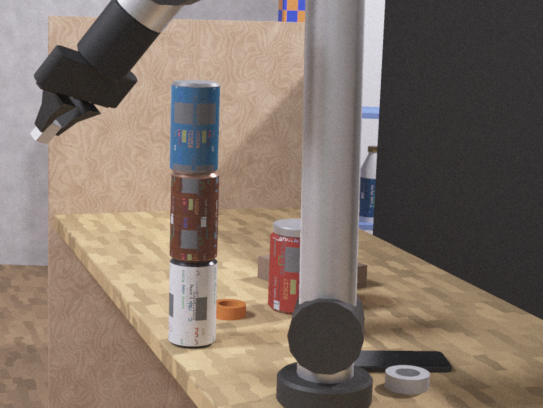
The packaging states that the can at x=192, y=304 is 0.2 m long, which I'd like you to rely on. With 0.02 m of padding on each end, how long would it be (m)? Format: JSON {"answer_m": 0.24}
